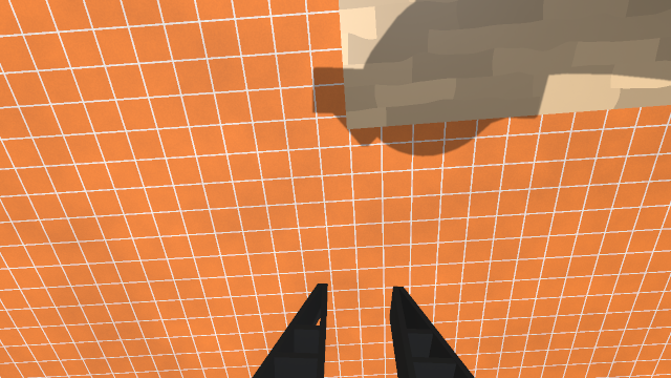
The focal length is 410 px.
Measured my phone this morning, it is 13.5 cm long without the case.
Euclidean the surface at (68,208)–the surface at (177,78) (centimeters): 10.8
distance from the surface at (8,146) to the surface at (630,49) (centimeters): 32.5
